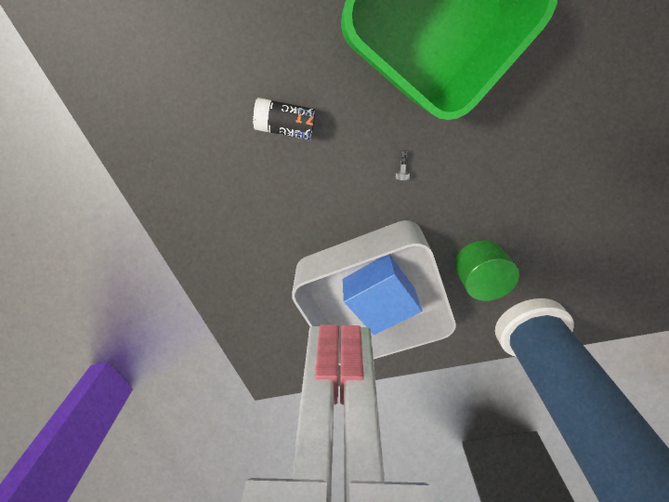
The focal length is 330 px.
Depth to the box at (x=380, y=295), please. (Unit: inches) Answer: 13.7 inches.
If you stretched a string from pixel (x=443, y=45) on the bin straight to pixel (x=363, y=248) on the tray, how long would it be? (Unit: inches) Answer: 7.5 inches.
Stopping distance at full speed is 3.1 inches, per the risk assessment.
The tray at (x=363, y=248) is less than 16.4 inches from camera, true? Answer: Yep.
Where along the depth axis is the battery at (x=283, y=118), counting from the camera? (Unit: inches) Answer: 10.7 inches.
